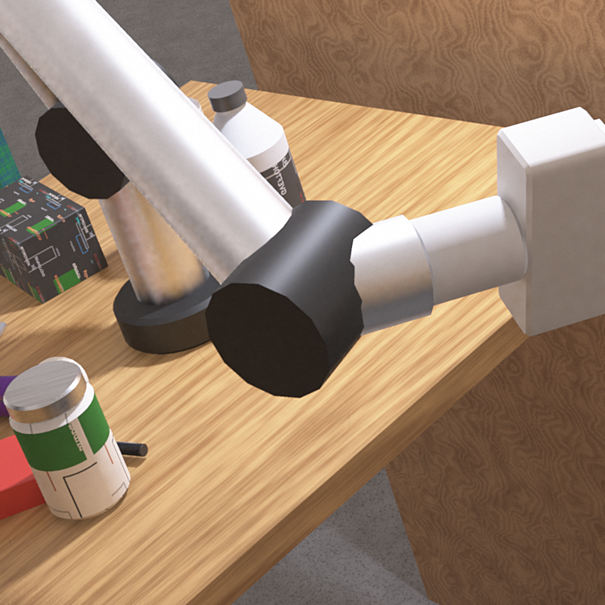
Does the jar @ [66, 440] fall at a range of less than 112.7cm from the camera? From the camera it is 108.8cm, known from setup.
yes

